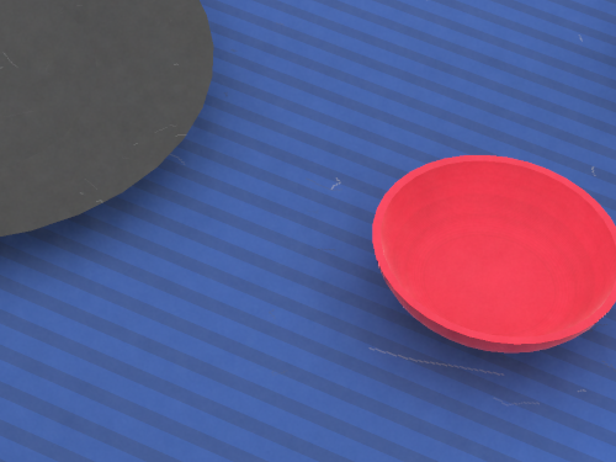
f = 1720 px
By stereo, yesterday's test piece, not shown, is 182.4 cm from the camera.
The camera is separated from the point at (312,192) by 64 cm.
